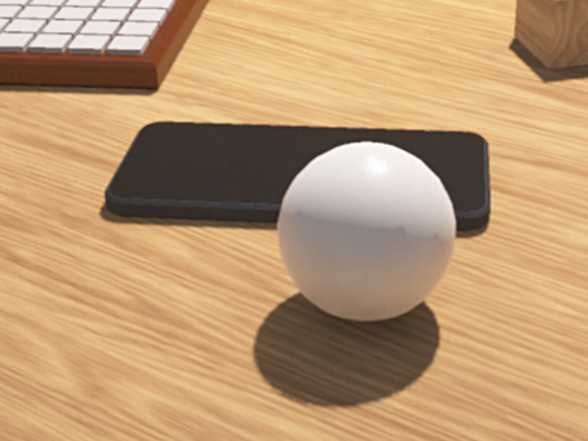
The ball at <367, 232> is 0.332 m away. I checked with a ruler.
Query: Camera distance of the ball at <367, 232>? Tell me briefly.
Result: The distance from the camera to the ball at <367, 232> is 0.332 m.
